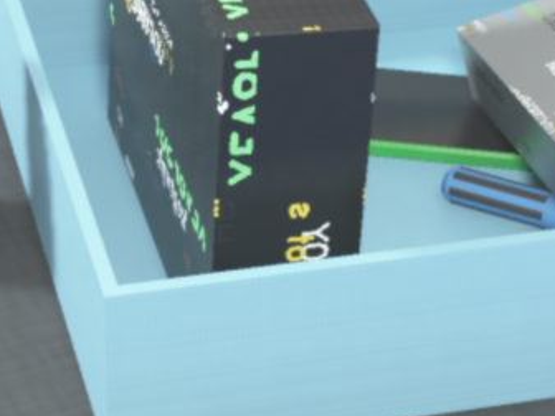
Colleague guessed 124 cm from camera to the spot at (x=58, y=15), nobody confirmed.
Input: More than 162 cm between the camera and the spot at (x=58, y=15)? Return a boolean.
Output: false
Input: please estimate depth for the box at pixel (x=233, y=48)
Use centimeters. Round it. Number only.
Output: 89
